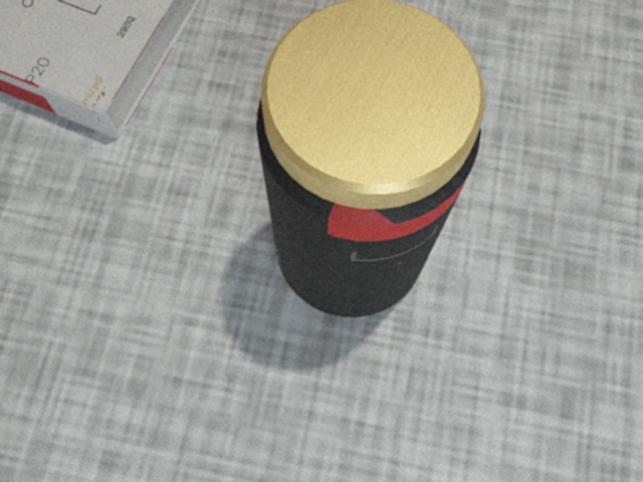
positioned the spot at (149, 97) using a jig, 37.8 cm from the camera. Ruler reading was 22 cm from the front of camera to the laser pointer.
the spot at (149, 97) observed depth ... 37.8 cm
